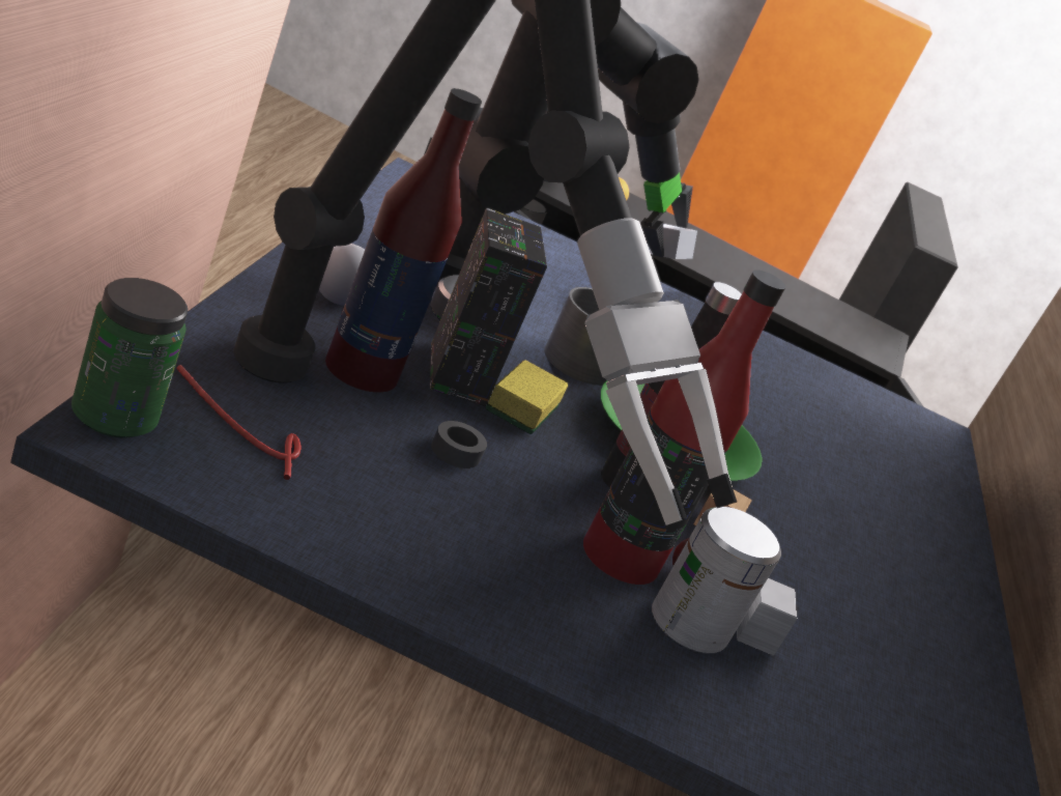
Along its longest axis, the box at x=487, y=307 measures 191 millimeters.
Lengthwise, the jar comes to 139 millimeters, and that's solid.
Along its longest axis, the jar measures 139 millimeters.
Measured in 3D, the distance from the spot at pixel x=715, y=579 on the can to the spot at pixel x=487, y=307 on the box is 398 millimeters.
